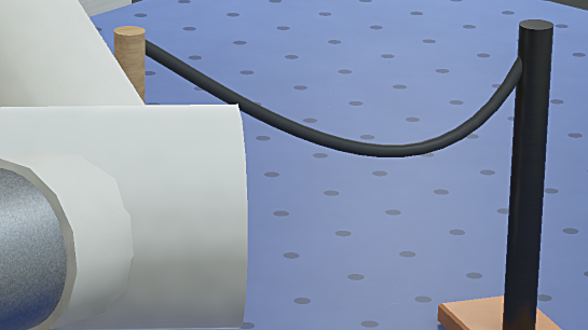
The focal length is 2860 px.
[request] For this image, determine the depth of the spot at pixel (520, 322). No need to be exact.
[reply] I'd estimate 1.9 m.
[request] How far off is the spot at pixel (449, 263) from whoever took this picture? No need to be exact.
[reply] It's roughly 2 m from the lens.
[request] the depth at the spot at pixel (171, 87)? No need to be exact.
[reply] It's roughly 2.4 m from the lens.
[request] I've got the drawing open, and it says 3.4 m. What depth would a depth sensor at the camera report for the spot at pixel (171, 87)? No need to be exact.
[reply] Based on your figure, 3.4 m.
